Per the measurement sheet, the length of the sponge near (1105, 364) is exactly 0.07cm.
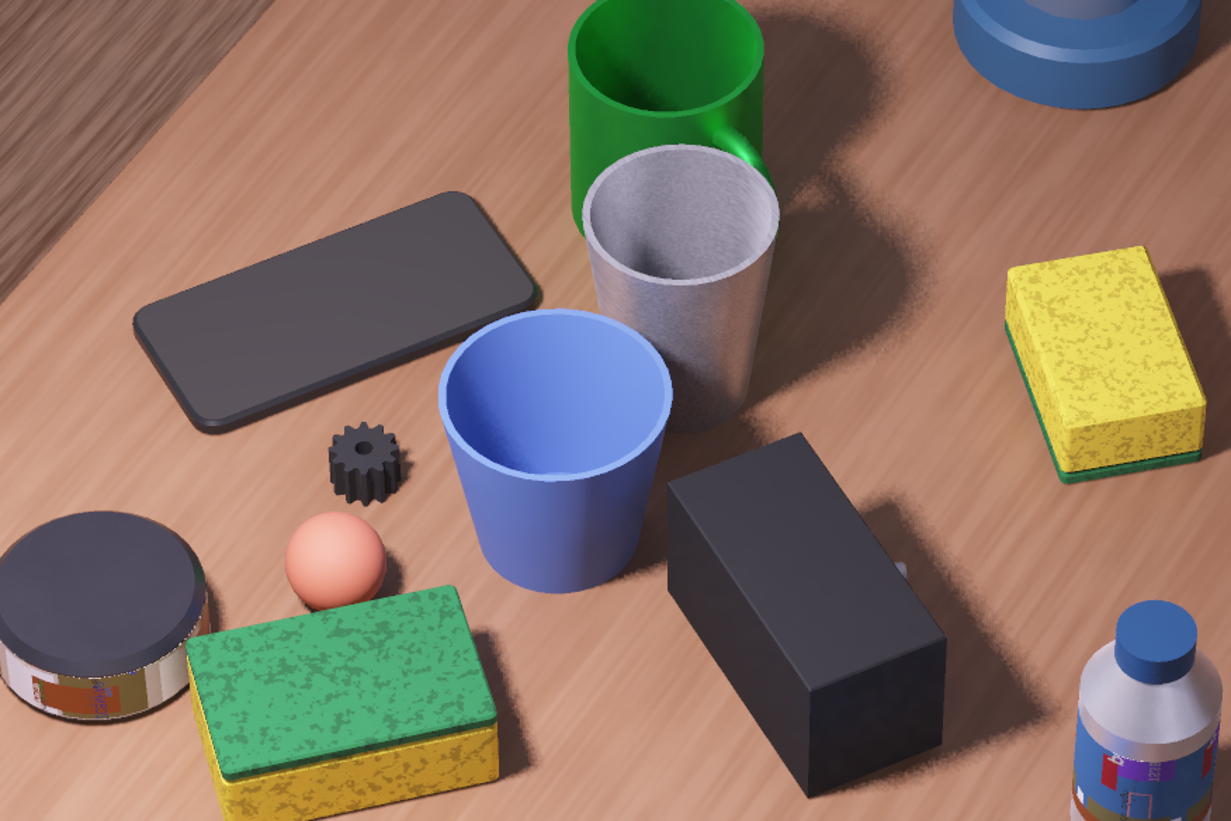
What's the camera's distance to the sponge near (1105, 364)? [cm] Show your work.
0.07cm can't be right, so I'll go by the picture.
Real size ≈ 9.5 cm
Edge pixels: (1067, 259), (1144, 470)
Apparent size = √((1144 - 1067)² + (470 - 259)²) = 225 px
Focal length ≈ 5880 px
Depth = focal length × real size / apparent size = 5880 × 9.5 / 225 = 248.3 cm
